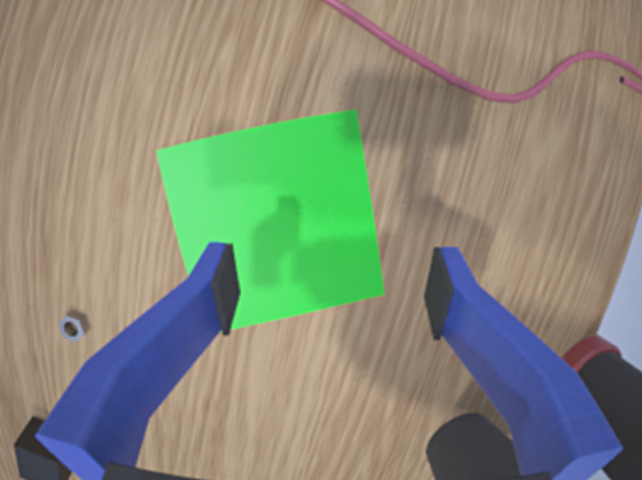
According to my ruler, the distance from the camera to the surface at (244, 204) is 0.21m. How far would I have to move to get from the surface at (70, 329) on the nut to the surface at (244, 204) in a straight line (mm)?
~139 mm
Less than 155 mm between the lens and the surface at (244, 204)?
No
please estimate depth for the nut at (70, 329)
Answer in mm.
~210 mm
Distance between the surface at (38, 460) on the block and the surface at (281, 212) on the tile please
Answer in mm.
~240 mm
